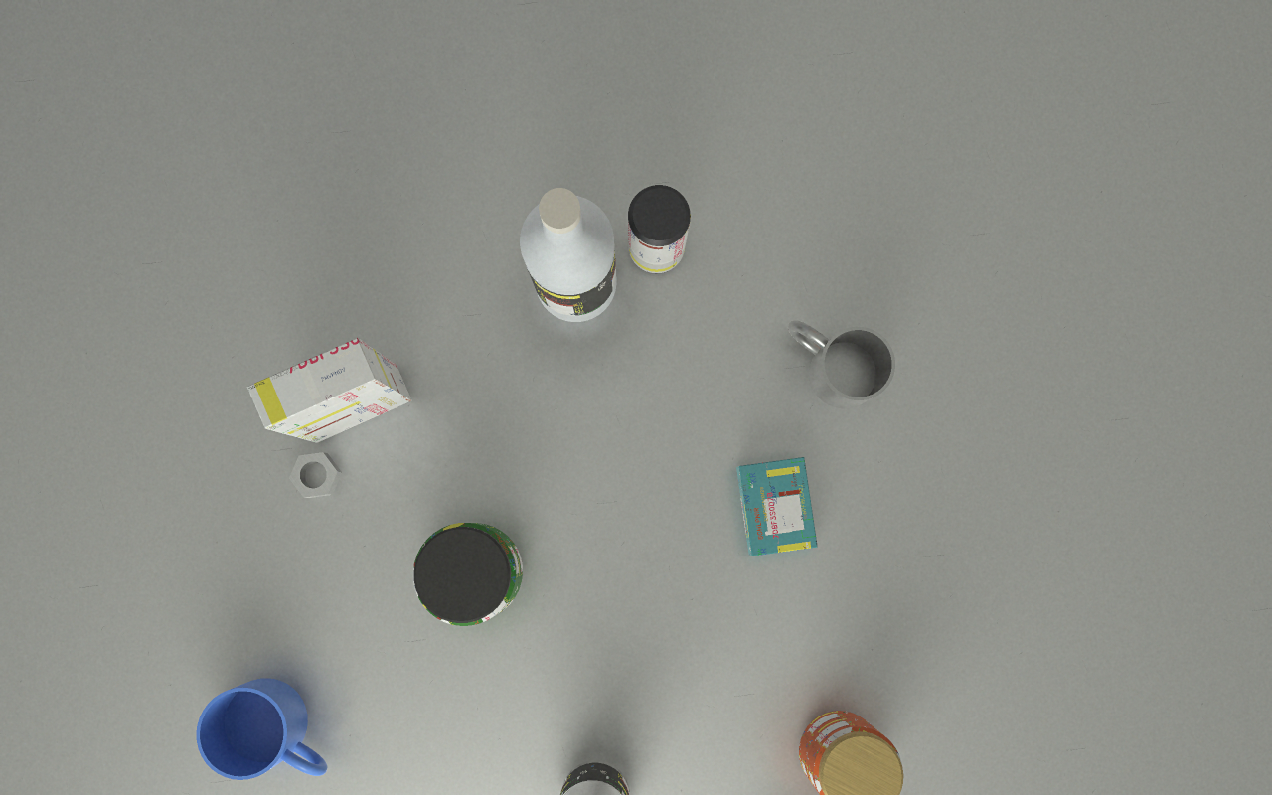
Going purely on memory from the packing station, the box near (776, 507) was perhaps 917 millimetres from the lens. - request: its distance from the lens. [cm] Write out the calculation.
Physical size ~ 6.2 cm
Opposite edges: (742, 511), (810, 501)
Apparent size = sqrt((810 - 742)**2 + (511 - 501)**2) = 69 px
Focal length ~ 1390 px
Depth = focal length * physical size / apparent size = 1390 * 6.2 / 69 = 124.9 cm
